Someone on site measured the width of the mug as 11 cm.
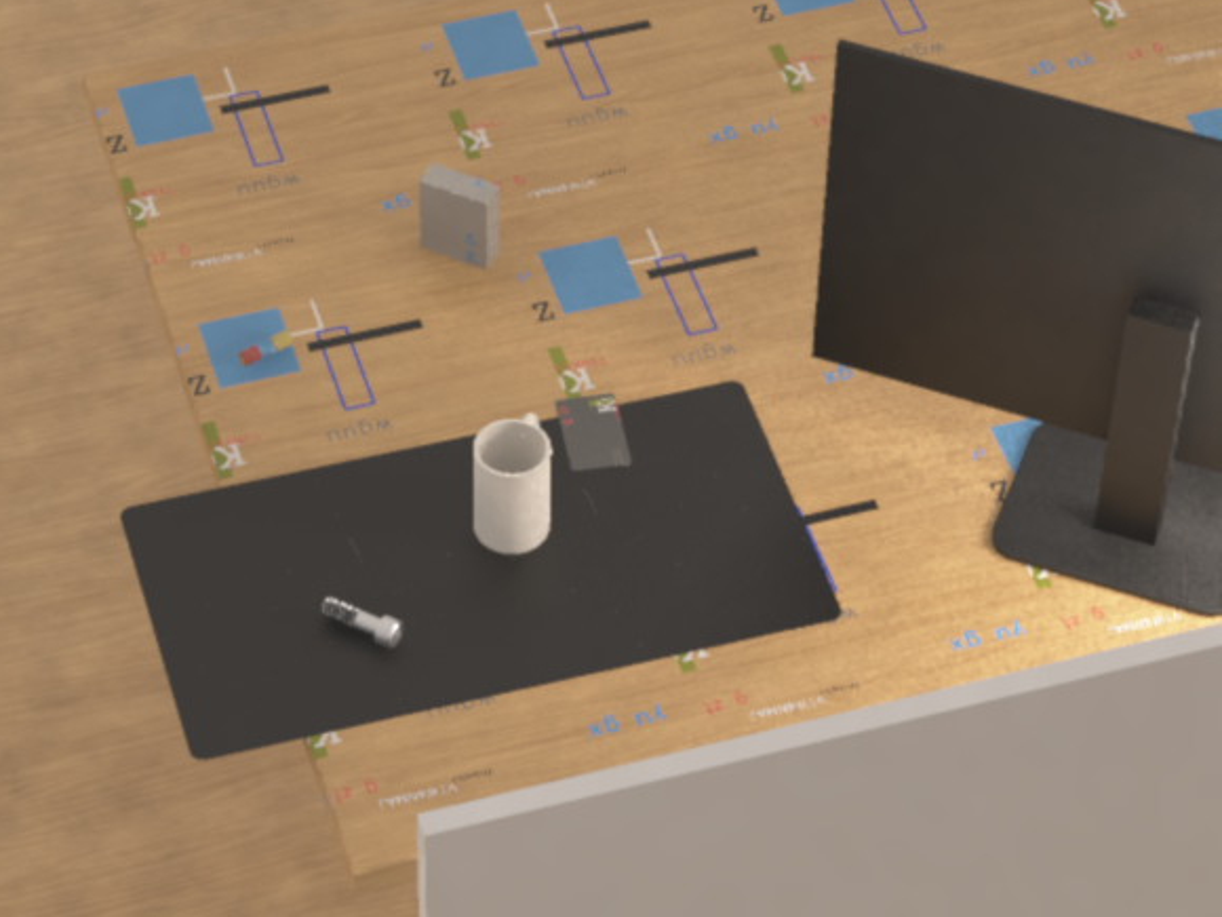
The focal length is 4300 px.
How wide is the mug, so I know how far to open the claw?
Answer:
11 cm
